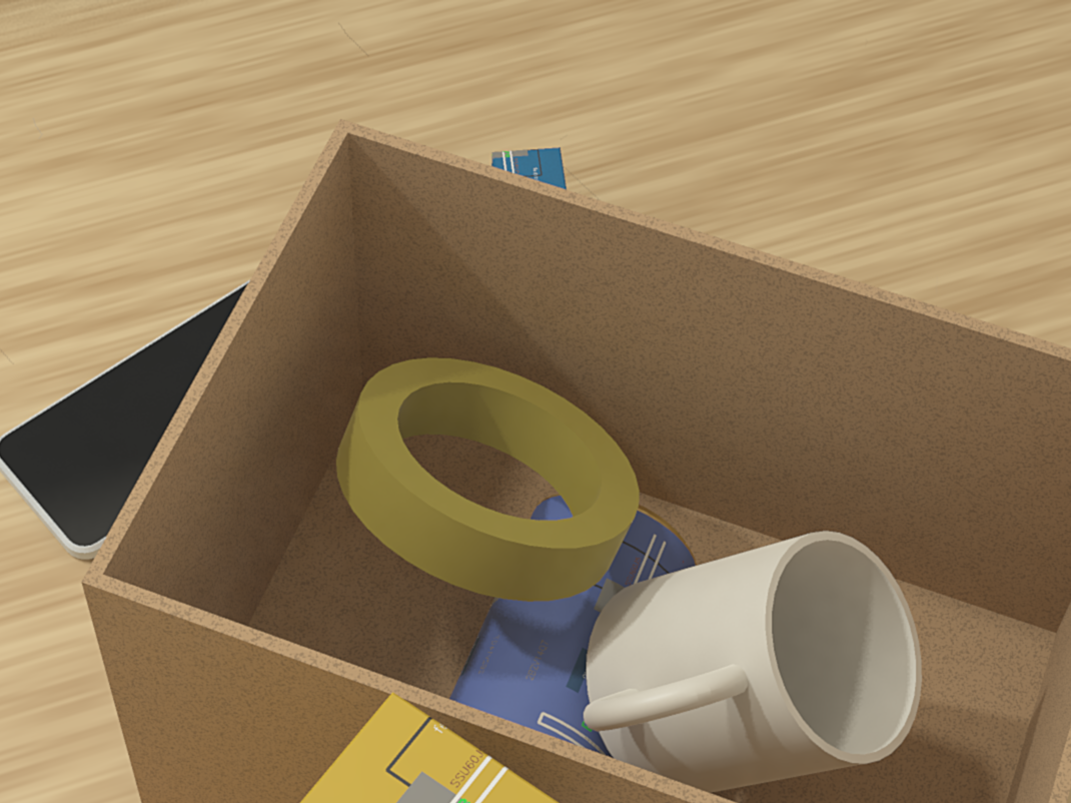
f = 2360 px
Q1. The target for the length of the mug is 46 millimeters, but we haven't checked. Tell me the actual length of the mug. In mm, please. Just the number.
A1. 114

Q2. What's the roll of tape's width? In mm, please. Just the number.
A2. 102

